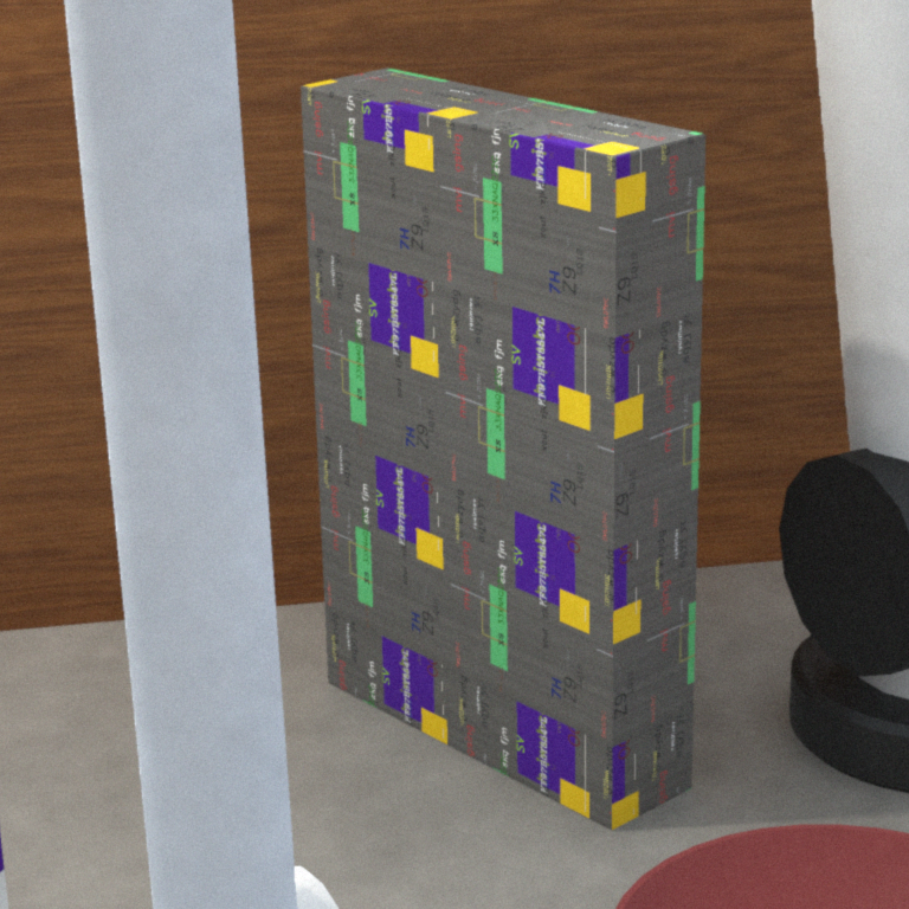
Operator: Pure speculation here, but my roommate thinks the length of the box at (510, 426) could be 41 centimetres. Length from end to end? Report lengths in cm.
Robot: About 31.6 centimetres.
